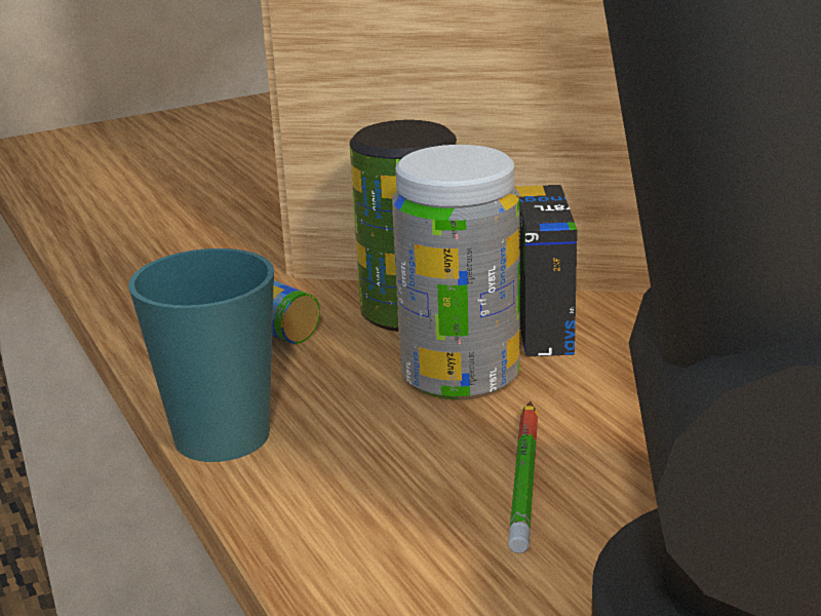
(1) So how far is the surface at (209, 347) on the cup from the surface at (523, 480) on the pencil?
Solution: 6.7 inches
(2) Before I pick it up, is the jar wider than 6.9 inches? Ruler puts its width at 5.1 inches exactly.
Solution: no
